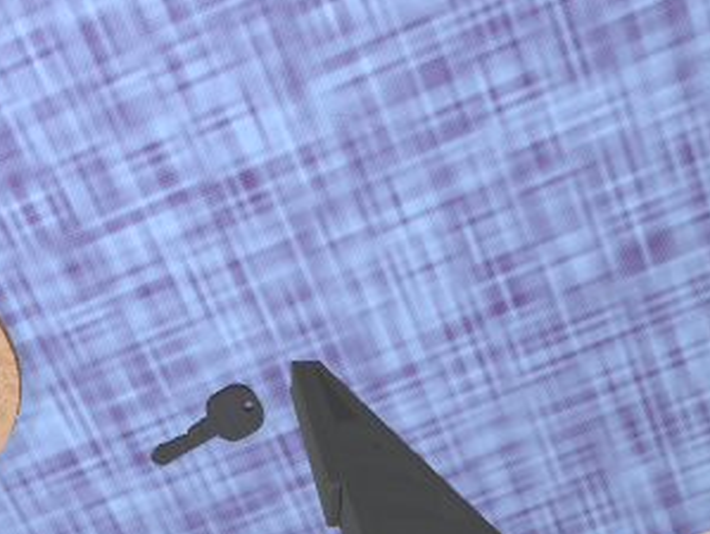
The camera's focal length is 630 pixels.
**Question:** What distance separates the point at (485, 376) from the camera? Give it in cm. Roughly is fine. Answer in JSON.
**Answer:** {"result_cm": 28}

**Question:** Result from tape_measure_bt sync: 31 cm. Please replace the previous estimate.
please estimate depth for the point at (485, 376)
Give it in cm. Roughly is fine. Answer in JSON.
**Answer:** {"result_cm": 31}

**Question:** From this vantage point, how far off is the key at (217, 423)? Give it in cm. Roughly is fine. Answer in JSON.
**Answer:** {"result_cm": 28}

